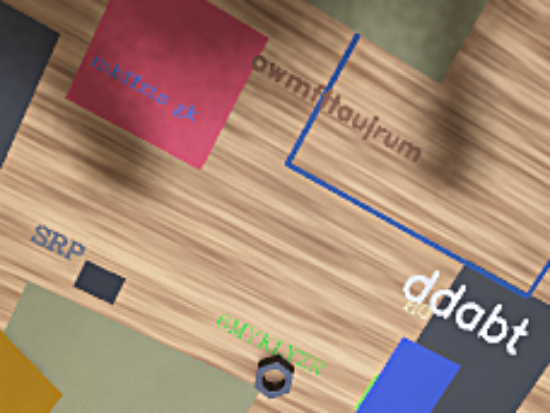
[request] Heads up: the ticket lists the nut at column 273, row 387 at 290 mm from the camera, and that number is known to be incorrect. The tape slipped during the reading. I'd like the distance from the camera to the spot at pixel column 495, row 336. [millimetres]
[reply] It's about 215 mm away.
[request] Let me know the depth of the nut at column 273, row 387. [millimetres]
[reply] The nut at column 273, row 387 sits about 221 mm away.
